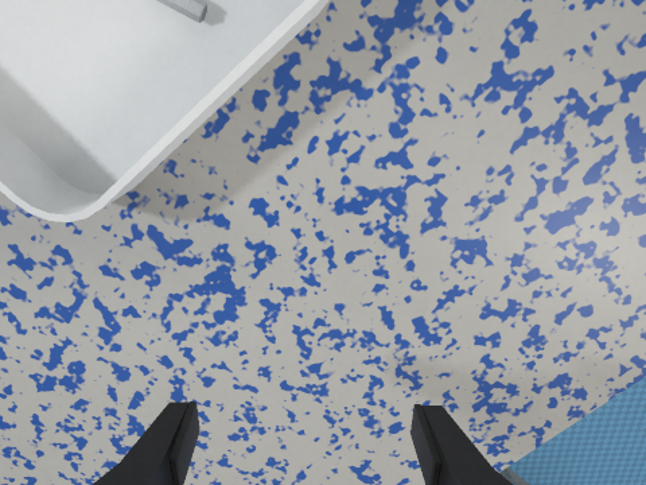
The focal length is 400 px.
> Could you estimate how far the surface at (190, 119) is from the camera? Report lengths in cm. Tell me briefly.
13.2 cm or so.
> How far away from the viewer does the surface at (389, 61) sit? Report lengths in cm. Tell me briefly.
Depth: 15.9 cm.
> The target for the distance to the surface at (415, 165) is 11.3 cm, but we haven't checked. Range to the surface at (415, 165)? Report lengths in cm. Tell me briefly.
Maybe 17.5 cm.
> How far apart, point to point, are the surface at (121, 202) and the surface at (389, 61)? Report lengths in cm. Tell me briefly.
Estimated: 12.8 cm.
